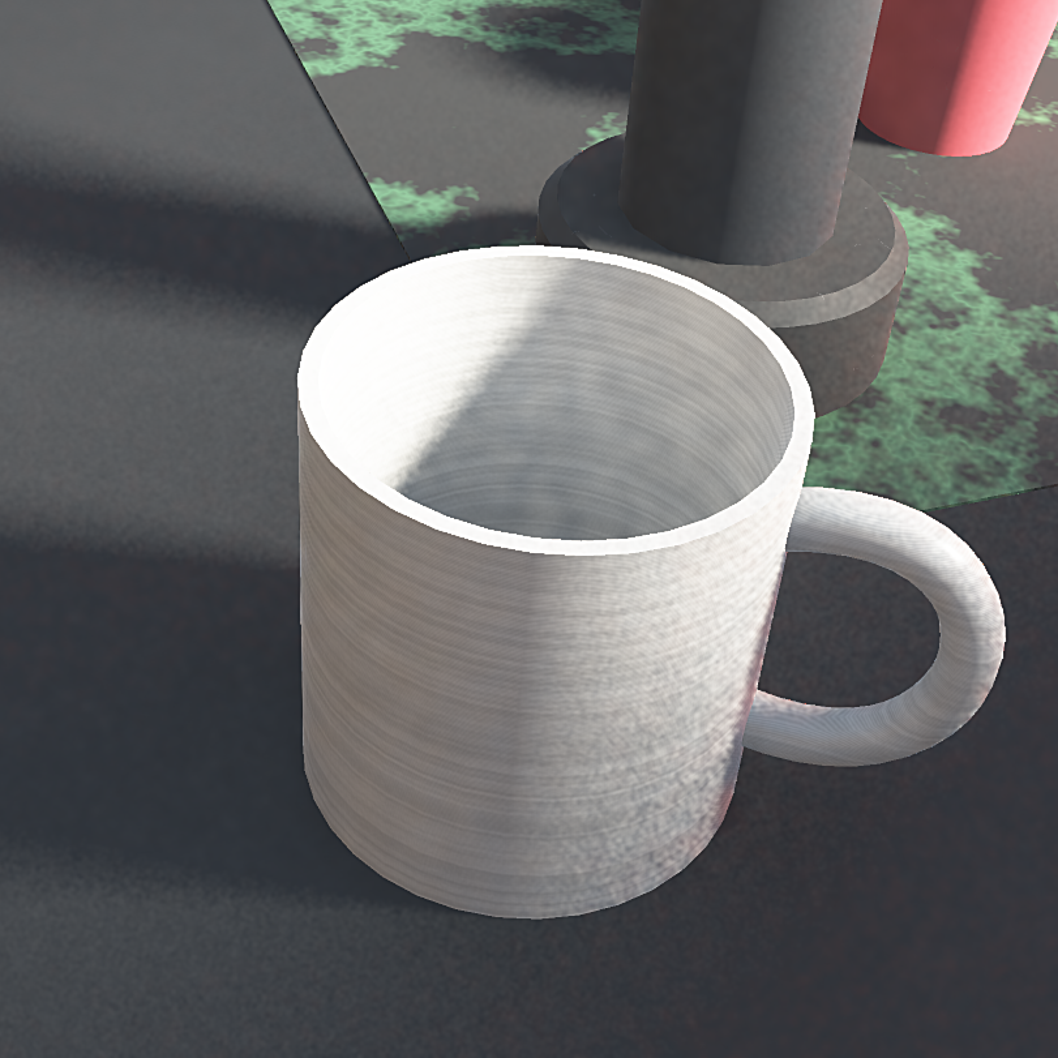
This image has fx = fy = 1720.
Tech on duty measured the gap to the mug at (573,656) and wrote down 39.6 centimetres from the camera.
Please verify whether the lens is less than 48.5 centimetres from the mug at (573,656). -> yes
